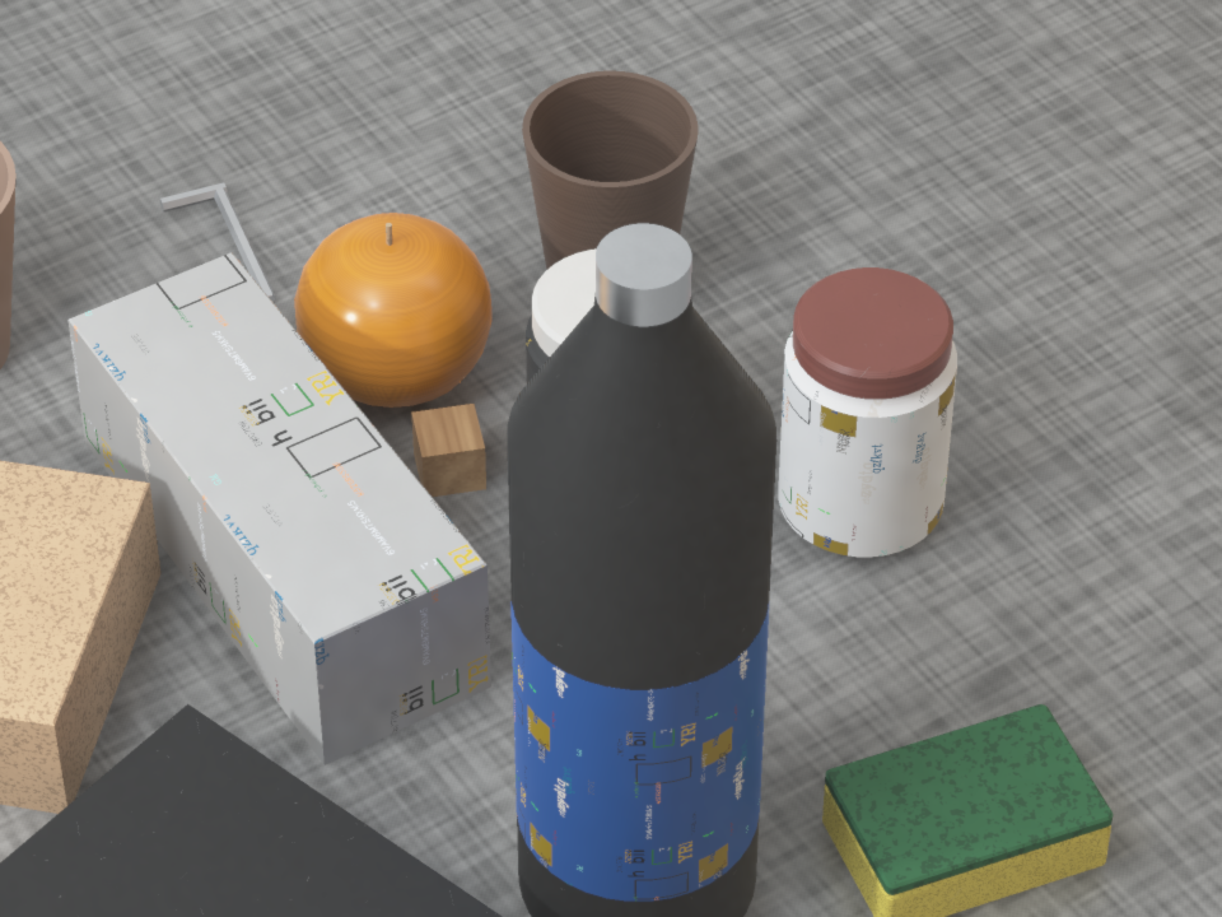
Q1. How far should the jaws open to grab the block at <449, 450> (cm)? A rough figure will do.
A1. about 3 cm

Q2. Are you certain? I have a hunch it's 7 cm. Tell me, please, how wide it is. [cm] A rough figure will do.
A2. about 3 cm

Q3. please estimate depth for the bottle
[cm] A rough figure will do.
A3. about 124 cm

